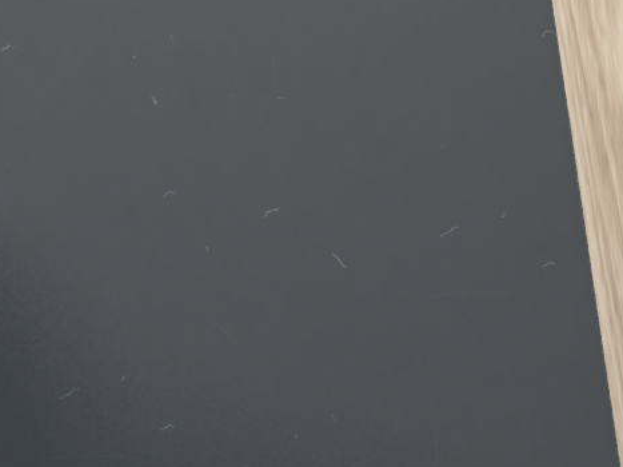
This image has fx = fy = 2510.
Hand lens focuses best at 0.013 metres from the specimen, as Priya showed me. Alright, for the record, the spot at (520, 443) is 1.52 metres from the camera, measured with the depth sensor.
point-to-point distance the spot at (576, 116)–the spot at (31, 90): 0.33 metres
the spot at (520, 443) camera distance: 1.52 metres
